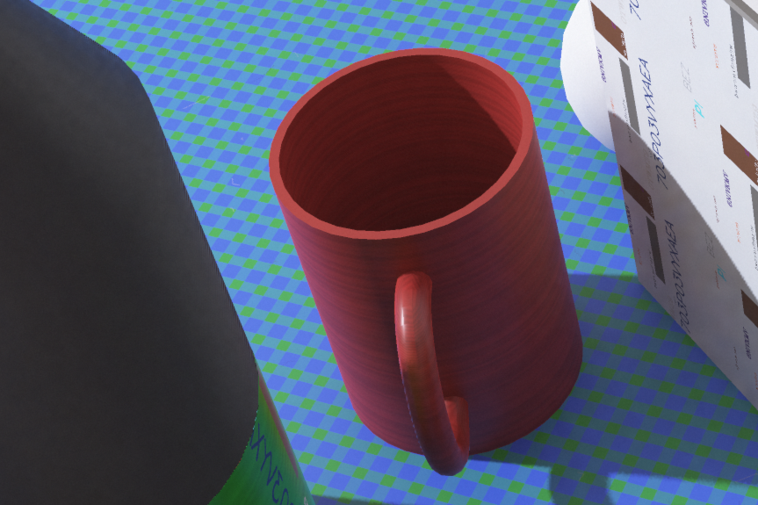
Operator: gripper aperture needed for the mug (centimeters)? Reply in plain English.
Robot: Probably around 7.4 centimeters.
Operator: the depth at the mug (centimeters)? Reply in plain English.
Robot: I'd estimate 57 centimeters.
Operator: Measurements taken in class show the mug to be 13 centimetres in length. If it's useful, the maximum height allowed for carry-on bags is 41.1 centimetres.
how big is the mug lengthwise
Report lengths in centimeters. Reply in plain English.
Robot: You said it's 13 centimeters.
